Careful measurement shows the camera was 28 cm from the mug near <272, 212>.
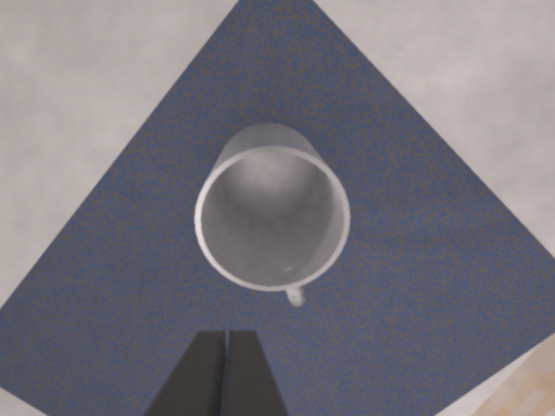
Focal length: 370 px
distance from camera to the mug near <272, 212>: 28 cm.
